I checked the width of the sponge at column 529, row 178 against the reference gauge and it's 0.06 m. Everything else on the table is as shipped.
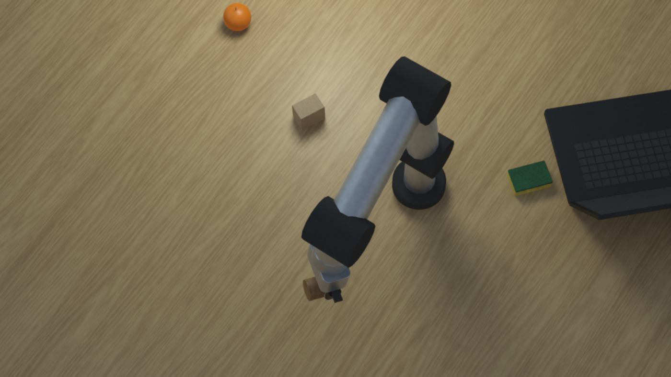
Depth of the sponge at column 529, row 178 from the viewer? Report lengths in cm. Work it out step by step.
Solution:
Physical size ≈ 6.0 cm (given)
Edge pixels: (526, 165), (533, 190)
Size in pixels = √((533 − 526)² + (190 − 165)²) = 26 px
Focal length ≈ 1170 px
Depth = focal length × physical size ÷ size in pixels = 1170 × 6.0 ÷ 26 = 270.0 cm
